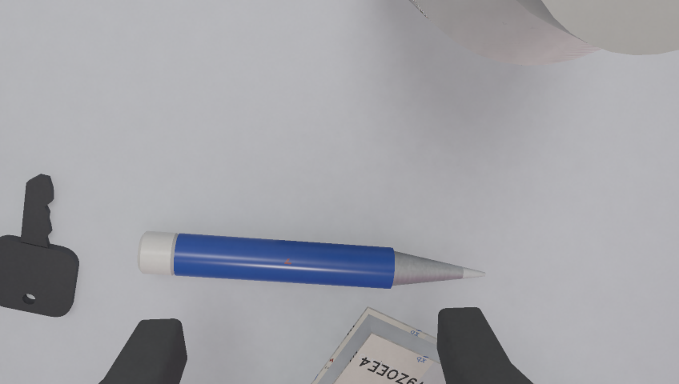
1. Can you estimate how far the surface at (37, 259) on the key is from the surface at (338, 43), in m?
0.112
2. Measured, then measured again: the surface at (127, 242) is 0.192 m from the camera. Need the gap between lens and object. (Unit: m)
0.192
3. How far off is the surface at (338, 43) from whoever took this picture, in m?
0.168
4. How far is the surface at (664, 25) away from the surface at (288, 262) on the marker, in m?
0.134
